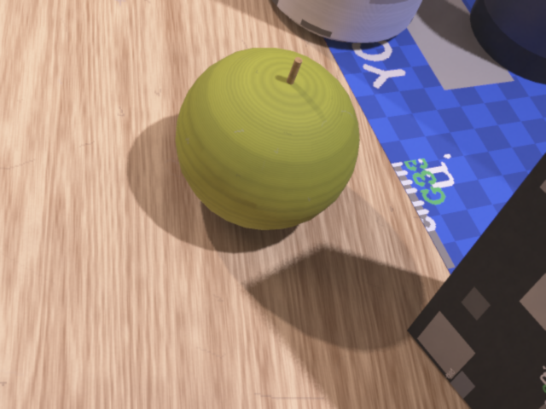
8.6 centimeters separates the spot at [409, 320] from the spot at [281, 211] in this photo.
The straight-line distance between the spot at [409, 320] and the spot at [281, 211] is 8.6 centimeters.
